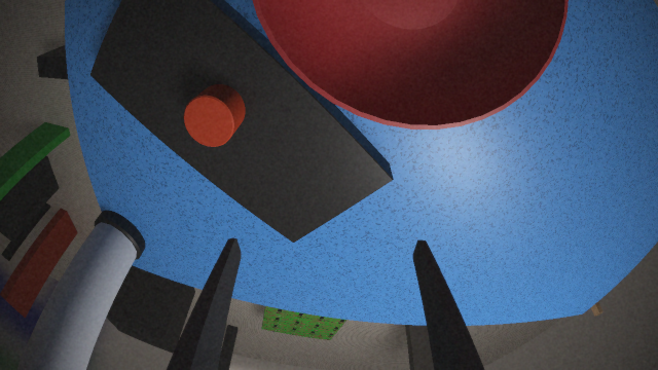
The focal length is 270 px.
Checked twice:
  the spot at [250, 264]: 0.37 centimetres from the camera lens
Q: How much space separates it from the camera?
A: Roughly 34.1 centimetres. The 0.37 centimetres figure must have the wrong number or unit.
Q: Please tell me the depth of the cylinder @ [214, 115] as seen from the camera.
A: Approximately 16 centimetres.
